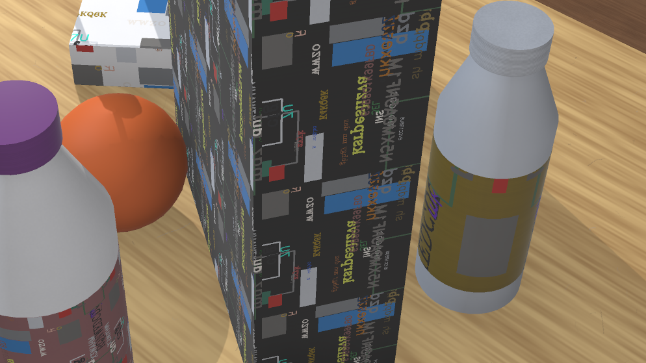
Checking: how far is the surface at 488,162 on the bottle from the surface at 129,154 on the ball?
~156 mm
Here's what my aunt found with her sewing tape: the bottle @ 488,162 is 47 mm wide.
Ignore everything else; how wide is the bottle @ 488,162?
47 mm
